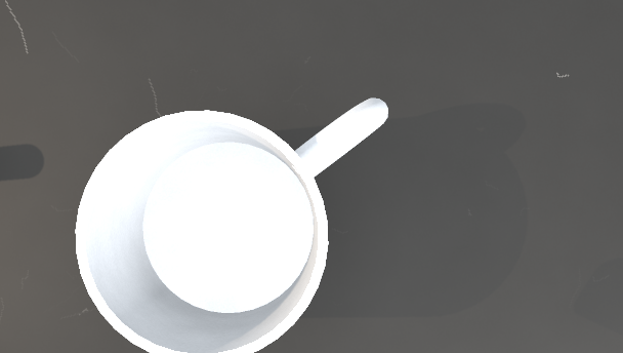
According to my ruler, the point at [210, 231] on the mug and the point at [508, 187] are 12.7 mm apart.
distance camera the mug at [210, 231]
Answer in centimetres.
Around 27.2cm.
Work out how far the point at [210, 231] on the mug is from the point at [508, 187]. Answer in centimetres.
That 12.7 mm doesn't fit this picture. I'd estimate 12.7cm.
